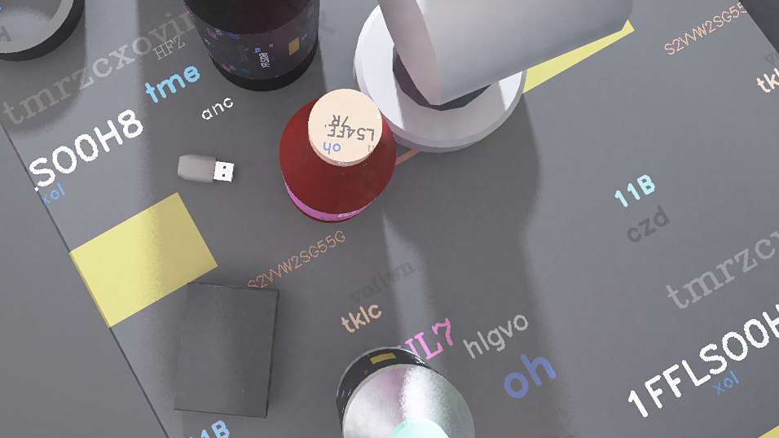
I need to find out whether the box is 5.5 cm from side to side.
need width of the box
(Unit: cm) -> 5.8 cm.
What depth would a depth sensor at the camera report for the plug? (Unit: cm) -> 57.6 cm.
